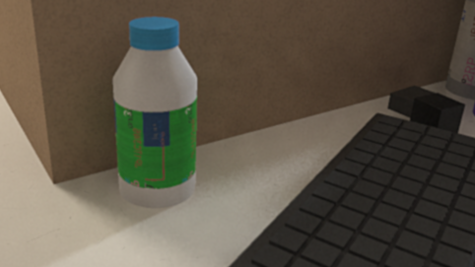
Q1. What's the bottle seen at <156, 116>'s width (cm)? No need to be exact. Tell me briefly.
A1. Around 5 cm across.

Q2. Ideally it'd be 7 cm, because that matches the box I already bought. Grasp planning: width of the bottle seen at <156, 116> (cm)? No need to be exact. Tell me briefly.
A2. Roughly 5 cm.

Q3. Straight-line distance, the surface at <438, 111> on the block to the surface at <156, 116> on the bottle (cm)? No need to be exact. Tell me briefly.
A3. Estimated: 25 cm.

